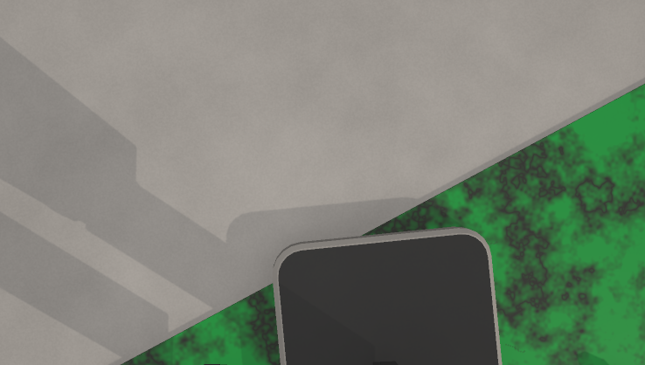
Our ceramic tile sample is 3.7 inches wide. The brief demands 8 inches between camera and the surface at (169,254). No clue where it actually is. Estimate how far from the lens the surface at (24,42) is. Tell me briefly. It's 6.1 inches away.
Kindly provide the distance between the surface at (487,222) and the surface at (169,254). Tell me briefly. Straight line: 4.5 inches.
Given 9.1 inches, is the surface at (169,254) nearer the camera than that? yes
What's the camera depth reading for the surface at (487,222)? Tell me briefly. Close to 6.7 inches.
